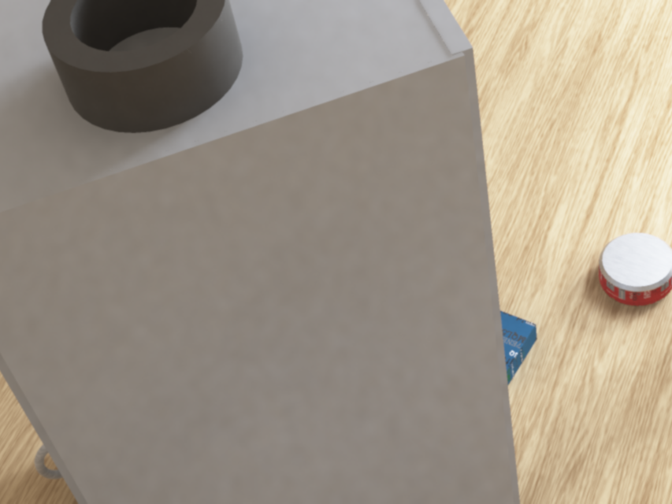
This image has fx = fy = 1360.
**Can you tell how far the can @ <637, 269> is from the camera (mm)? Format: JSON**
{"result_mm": 1513}

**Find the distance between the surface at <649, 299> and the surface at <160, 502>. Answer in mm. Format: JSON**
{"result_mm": 696}

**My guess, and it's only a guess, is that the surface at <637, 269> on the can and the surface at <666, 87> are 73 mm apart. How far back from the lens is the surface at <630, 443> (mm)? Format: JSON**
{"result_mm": 1413}

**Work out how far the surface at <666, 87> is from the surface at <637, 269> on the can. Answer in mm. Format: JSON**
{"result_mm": 334}

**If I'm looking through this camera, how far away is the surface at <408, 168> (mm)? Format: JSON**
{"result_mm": 851}

